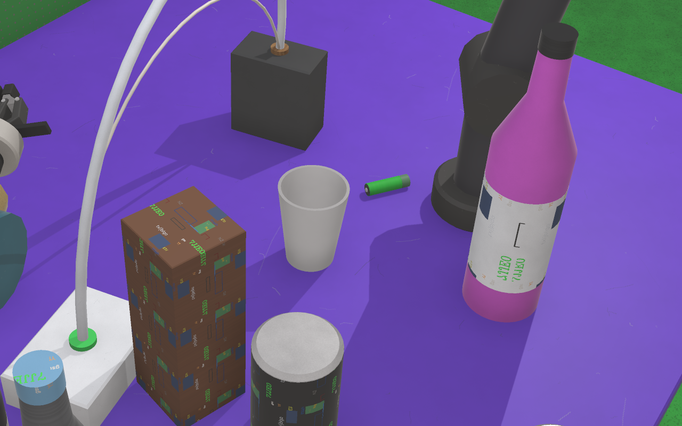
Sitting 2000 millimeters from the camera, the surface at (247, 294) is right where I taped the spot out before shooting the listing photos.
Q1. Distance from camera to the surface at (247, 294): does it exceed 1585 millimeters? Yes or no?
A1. Yes

